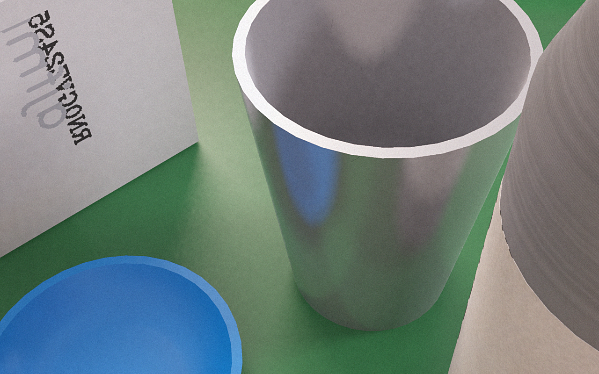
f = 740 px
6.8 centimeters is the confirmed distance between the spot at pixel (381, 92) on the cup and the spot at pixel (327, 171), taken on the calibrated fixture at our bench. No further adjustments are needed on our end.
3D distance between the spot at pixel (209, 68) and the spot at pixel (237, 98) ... 2.2 centimeters
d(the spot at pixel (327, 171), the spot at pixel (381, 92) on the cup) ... 6.8 centimeters
